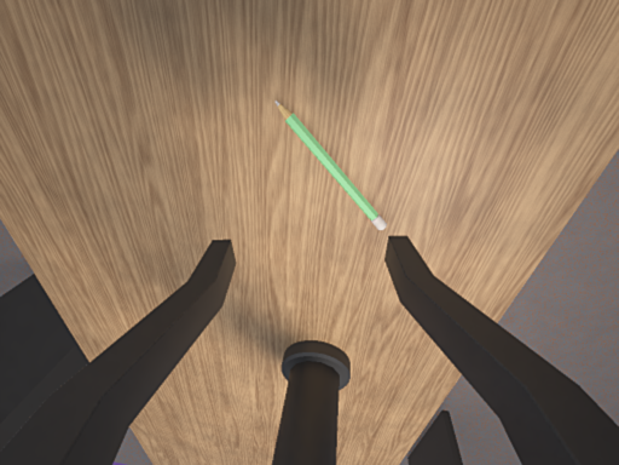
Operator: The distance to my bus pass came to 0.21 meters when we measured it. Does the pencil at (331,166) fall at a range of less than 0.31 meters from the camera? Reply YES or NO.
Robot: YES.
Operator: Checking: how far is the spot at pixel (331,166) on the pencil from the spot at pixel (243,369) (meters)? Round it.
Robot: About 0.34 meters.
